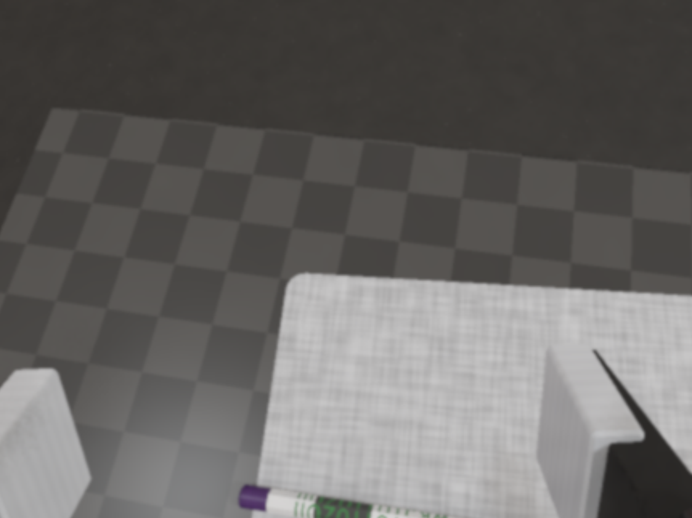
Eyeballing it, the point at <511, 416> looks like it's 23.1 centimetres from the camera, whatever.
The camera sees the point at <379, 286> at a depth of 33 centimetres.
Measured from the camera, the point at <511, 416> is 29.7 centimetres away.
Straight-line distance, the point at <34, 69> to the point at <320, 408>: 152.1 centimetres.
